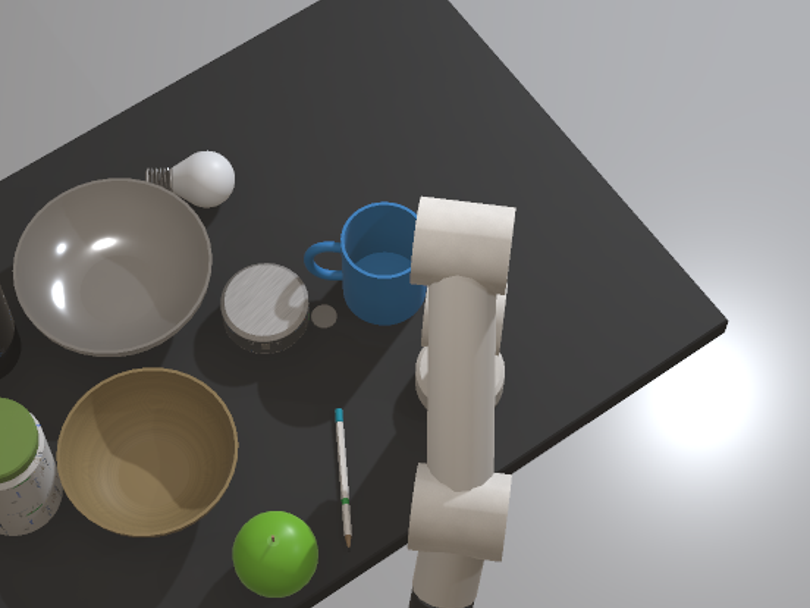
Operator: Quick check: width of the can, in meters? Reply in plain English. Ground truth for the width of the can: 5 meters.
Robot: About 0.08 meters, going by the photo. Is 5 meters a typo?
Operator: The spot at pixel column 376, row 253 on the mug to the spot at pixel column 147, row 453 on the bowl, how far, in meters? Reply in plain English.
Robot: Around 0.3 meters, point to point.
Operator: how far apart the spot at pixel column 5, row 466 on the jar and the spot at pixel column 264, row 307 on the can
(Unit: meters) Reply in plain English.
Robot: The distance is about 0.31 meters.
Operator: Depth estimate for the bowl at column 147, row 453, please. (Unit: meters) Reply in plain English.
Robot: Roughly 1.83 meters.
